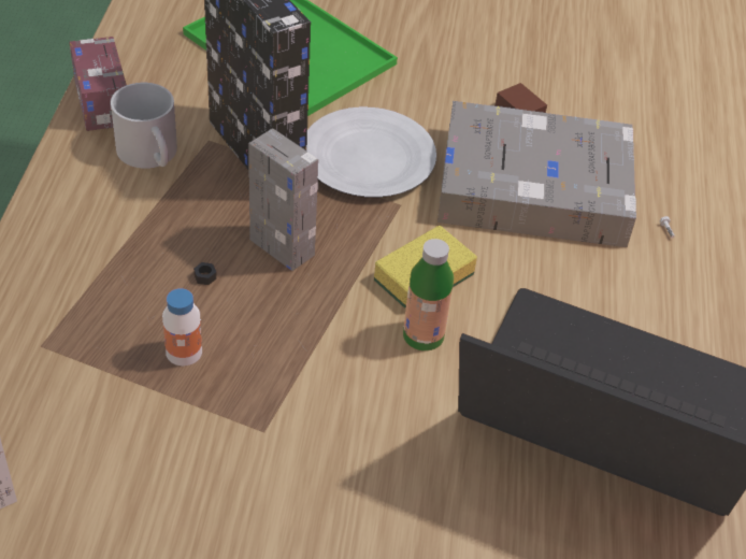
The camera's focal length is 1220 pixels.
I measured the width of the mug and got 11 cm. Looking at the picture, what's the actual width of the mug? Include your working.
Real size = 11.0 cm (your figure)
There's nothing to calculate: the width is 11.0 cm.
